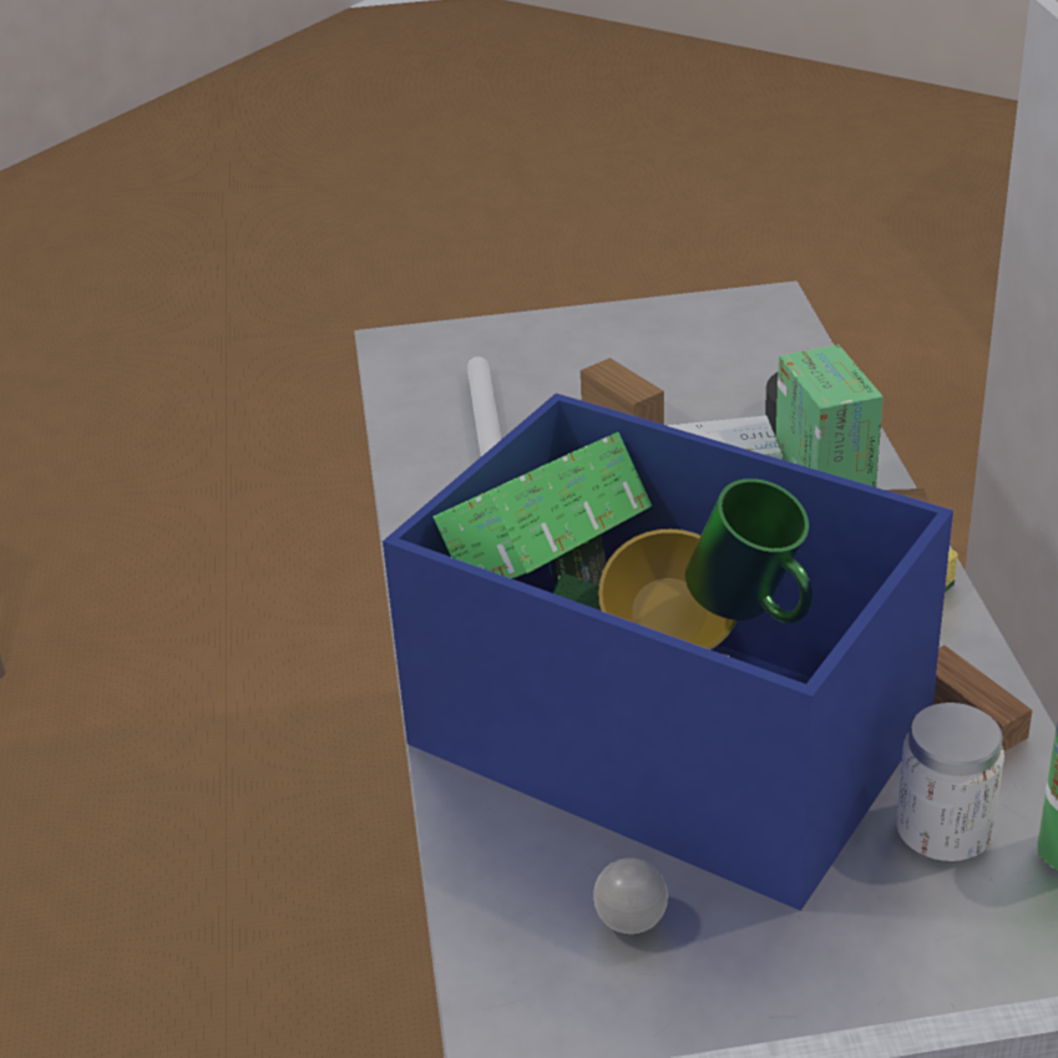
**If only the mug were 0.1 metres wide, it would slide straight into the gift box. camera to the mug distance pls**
1.37 metres

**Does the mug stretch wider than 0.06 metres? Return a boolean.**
true

